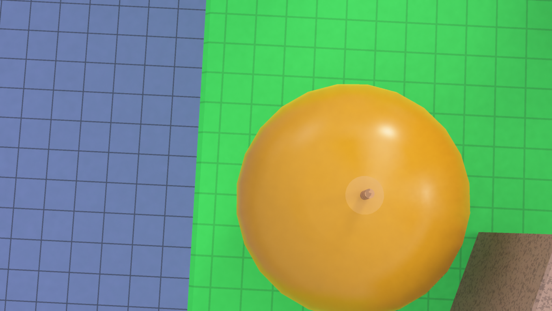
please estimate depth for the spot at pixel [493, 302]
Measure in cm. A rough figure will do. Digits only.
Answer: 22
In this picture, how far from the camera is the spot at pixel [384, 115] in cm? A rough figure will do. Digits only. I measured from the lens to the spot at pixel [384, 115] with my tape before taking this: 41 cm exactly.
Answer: 41
